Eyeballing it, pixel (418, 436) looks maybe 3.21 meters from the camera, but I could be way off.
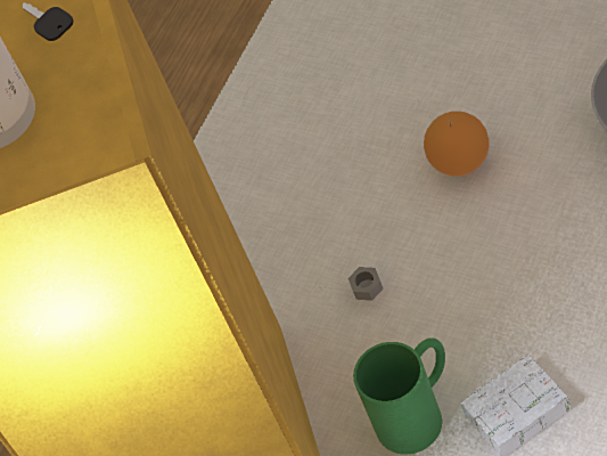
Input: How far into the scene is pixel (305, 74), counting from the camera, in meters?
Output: Maybe 2.41 m.
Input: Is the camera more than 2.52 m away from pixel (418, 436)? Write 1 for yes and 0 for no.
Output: 0
